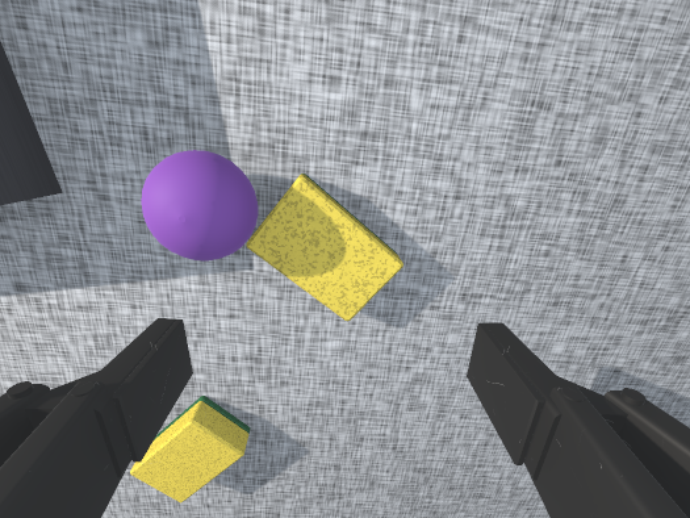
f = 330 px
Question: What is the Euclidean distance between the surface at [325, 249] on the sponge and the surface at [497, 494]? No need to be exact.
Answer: 14 in

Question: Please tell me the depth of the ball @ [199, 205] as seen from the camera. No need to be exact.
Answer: 7 in

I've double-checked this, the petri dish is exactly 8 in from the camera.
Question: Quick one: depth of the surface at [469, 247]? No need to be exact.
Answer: 10 in

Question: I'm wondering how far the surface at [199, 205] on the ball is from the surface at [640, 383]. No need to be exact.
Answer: 16 in

